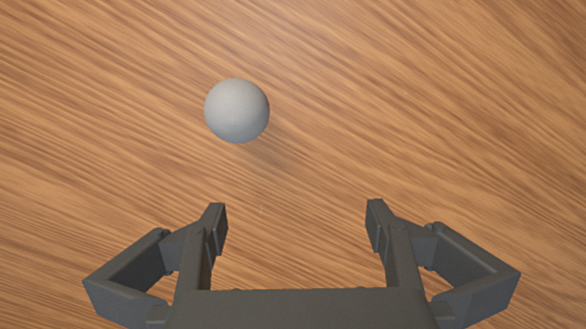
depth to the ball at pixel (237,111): 183 mm
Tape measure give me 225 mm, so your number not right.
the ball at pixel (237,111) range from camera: 225 mm
